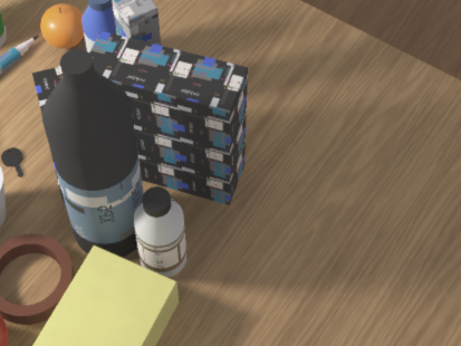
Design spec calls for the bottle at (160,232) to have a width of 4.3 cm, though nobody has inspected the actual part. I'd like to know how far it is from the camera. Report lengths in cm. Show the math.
Actual size ≈ 5.1 cm
Edge pixels: (136, 234), (184, 230)
Size in pixels = √((184 - 136)² + (234 - 230)²) = 48 px
Focal length ≈ 920 px
Distance = focal length · actual size / size in pixels = 920 · 5.1 / 48 = 97.8 cm
